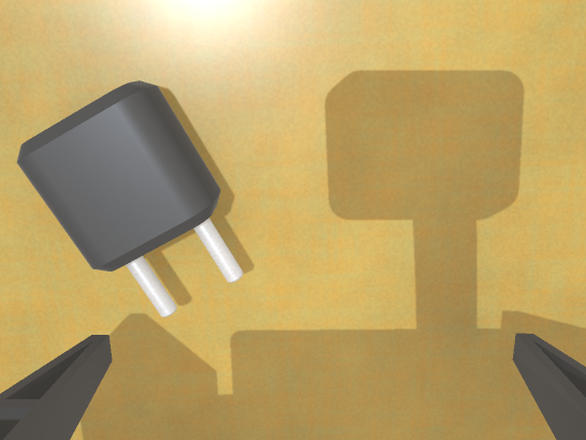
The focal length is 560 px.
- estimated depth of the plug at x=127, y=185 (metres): 0.12
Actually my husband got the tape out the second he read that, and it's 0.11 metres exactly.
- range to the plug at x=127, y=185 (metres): 0.11
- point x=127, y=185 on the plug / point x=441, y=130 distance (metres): 0.07
